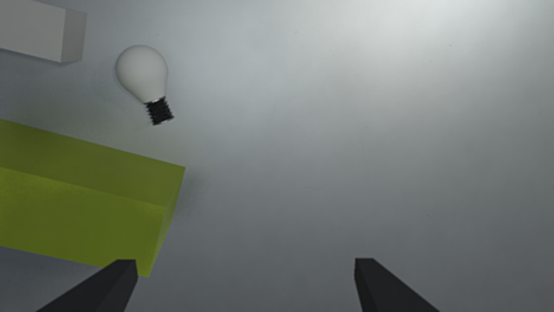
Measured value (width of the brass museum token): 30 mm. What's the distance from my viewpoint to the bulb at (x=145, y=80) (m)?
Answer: 0.247m
